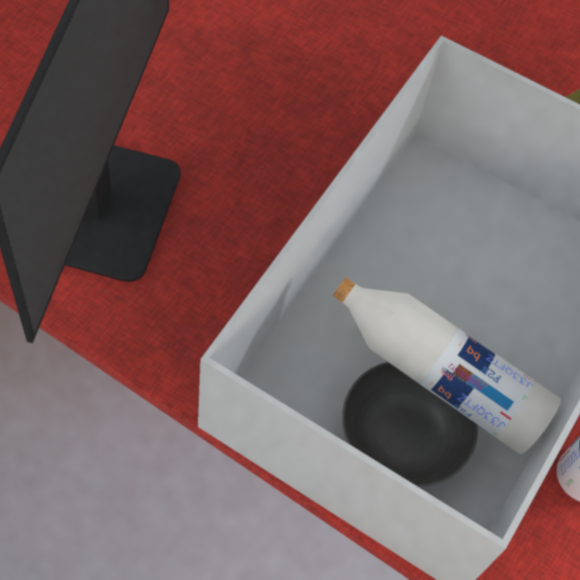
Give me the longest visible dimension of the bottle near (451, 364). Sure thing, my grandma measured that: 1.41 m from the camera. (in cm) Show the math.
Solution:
Depth ≈ 141.0 cm (from the question)
Edges: (338, 286), (543, 428)
Span in the image = sqrt((543 - 338)^2 + (428 - 286)^2) = 249 px
Focal length ≈ 1110 px
True span = depth * span in the image / focal length = 141.0 * 249 / 1110 = 31.6 cm
